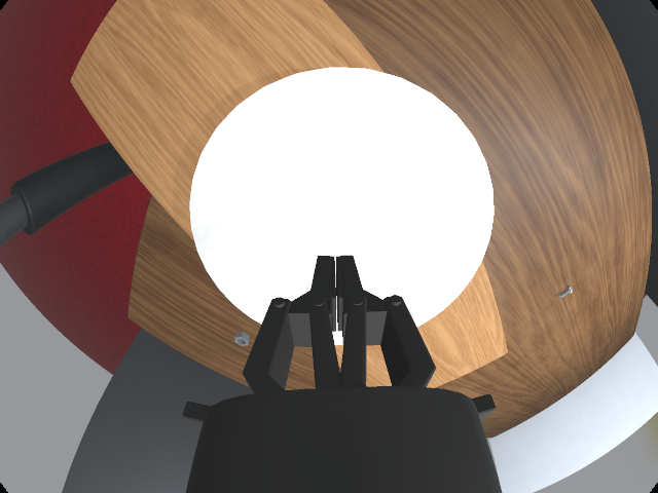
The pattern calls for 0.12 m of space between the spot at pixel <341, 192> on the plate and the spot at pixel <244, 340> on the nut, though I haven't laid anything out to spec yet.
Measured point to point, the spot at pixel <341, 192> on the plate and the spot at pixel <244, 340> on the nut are 0.207 m apart.
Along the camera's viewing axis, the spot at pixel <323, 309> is 0.09 m out.
